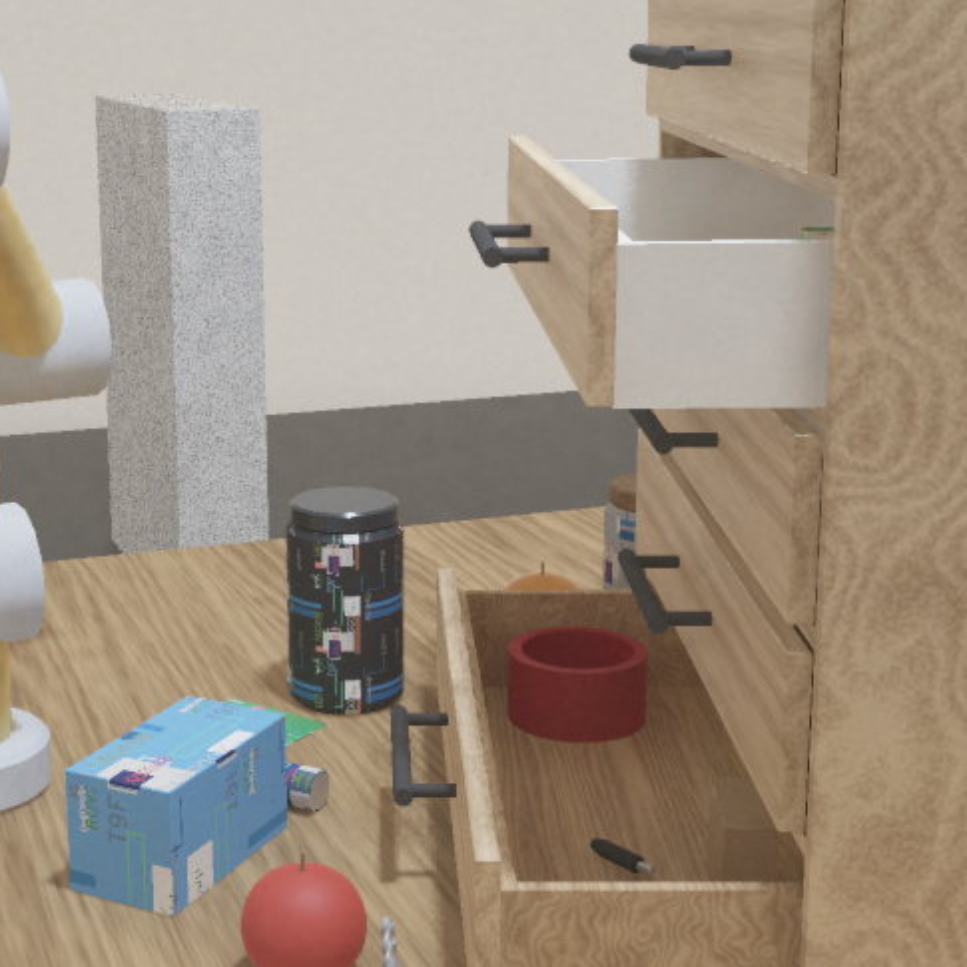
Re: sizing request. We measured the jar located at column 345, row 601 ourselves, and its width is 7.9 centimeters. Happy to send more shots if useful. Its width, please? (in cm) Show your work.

Physical size ≈ 7.9 cm, as given
There's nothing to calculate: the width is 7.9 cm.
